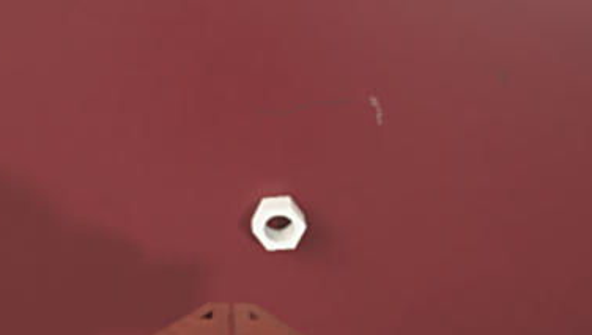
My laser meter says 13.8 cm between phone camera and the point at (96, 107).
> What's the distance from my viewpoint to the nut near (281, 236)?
Roughly 15.3 cm.
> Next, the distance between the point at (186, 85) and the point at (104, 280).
Roughly 5.9 cm.
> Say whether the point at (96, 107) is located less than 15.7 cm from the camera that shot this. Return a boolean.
True
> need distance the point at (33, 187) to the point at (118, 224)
Roughly 2.3 cm.
